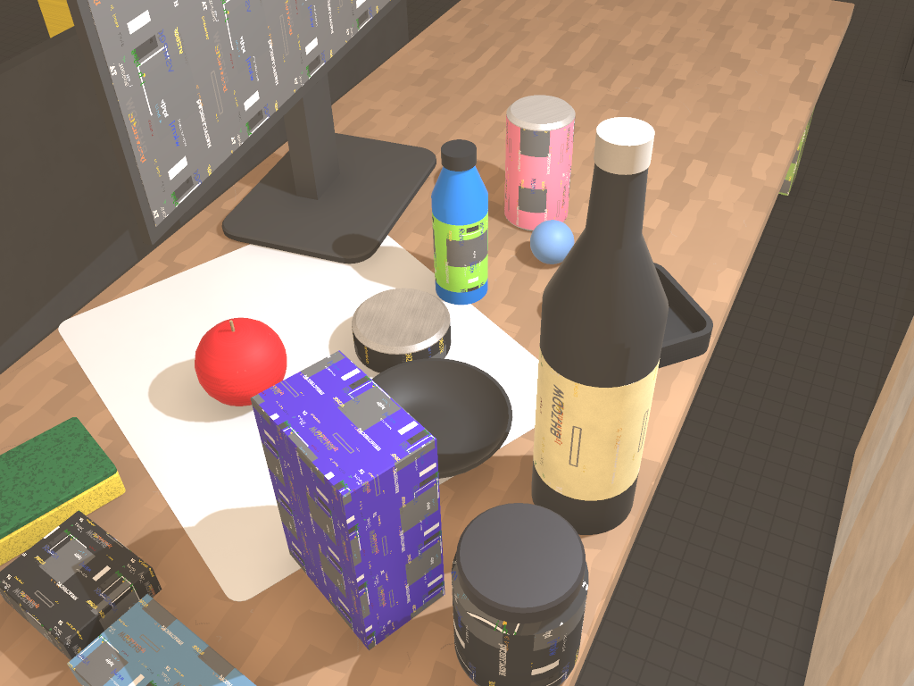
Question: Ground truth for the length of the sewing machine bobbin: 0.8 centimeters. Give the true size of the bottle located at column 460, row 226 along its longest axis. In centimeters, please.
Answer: Along its longest axis, the bottle located at column 460, row 226 measures 15.4 centimeters.

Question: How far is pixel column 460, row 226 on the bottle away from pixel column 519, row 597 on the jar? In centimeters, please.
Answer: Measured in 3D, the distance from pixel column 460, row 226 on the bottle to pixel column 519, row 597 on the jar is 37.1 centimeters.

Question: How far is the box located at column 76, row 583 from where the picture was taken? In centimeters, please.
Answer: Measured from the camera, the box located at column 76, row 583 is 58.4 centimeters away.

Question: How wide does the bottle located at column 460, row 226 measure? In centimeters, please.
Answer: For the bottle located at column 460, row 226, the width is 4.8 centimeters.

